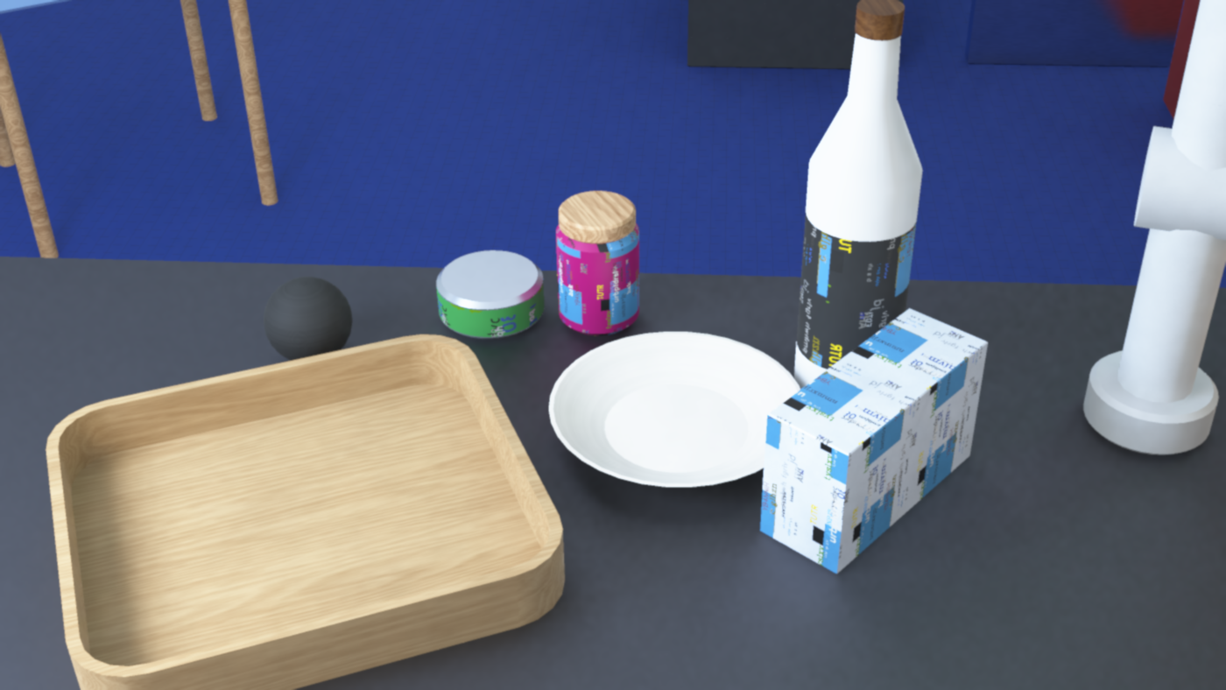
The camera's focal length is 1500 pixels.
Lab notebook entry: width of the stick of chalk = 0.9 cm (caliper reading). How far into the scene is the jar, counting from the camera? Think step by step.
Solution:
True span: about 6.3 cm
Edge pixels: (557, 263), (638, 263)
Span in the image = 638 - 557 = 81 px
Distance from the camera = focal length * true span / span in the image = 1500 * 6.3 / 81 = 116.7 cm
